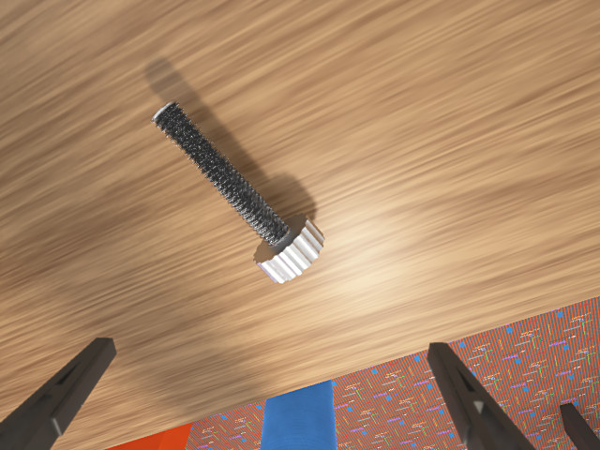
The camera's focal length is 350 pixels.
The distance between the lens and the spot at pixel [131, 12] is 20 centimeters.
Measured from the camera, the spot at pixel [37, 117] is 22.8 centimeters away.
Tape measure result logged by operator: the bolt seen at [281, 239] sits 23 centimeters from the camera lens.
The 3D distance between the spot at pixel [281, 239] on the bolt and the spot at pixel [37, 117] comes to 17.9 centimeters.
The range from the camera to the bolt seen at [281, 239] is 23 centimeters.
